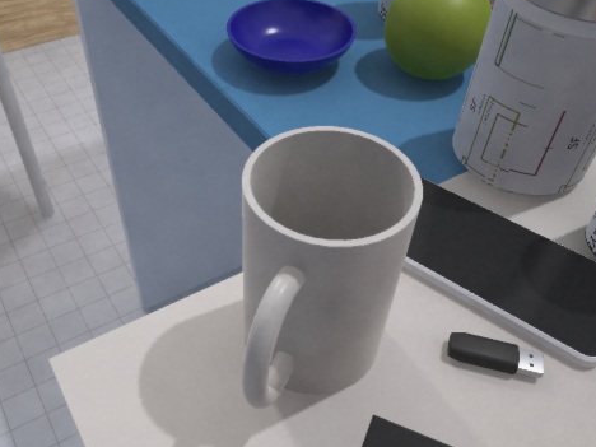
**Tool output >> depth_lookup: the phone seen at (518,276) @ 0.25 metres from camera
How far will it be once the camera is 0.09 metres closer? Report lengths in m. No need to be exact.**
It works out to 0.16 metres.

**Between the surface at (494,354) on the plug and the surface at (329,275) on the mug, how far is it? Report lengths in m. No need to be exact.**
Straight line: 0.09 metres.

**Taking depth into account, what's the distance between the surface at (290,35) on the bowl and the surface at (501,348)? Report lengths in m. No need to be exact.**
Straight line: 0.25 metres.

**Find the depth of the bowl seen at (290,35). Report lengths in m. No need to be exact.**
The camera is 0.39 metres from the bowl seen at (290,35).

